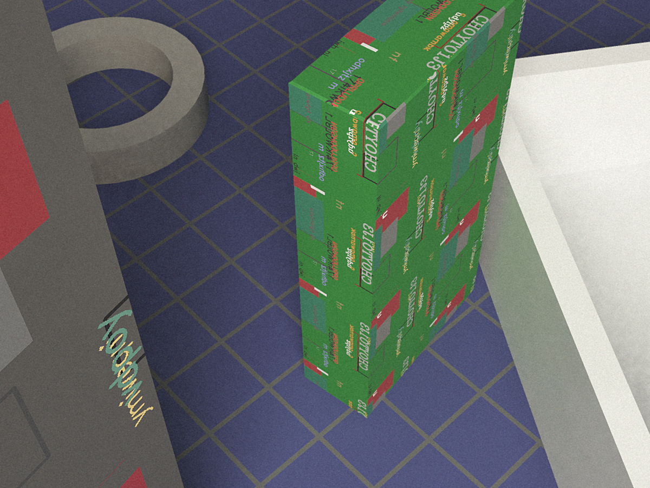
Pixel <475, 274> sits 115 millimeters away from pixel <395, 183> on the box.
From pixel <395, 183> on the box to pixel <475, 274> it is 115 millimeters.
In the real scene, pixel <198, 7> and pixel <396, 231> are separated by 248 millimeters, point to point.
